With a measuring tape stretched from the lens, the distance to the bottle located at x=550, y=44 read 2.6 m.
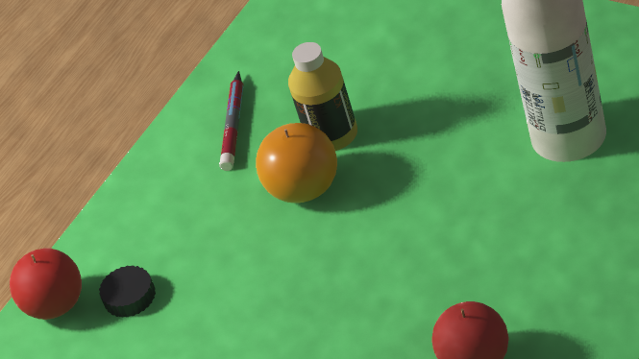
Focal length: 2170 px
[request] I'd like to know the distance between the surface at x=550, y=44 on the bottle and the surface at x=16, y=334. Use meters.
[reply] 0.8
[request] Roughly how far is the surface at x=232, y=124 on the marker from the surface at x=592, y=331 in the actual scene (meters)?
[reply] 0.6
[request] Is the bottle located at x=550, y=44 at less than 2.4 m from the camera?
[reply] Nope
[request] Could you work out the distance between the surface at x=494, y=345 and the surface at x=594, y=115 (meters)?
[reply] 0.4
